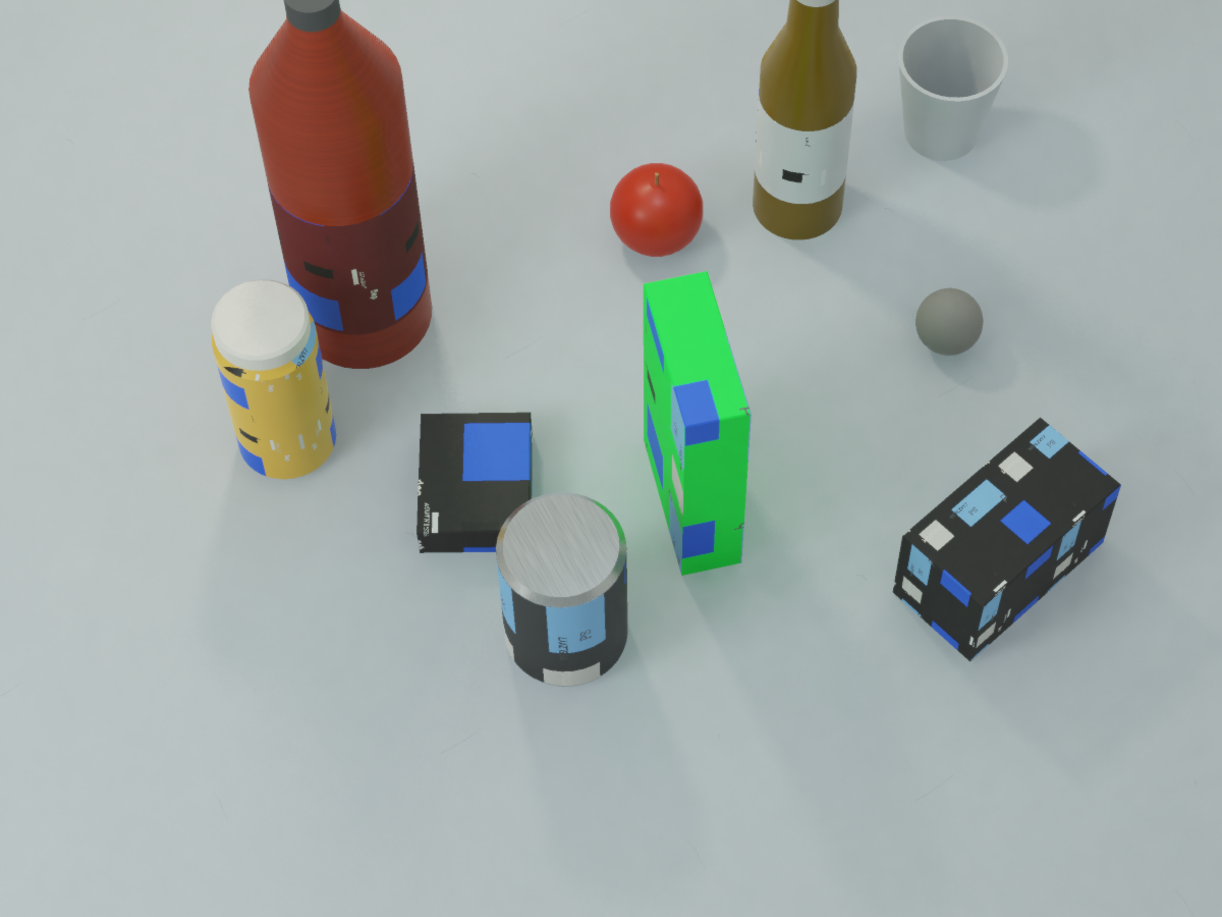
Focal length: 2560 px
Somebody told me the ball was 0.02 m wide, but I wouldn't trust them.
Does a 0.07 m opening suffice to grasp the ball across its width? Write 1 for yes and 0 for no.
1
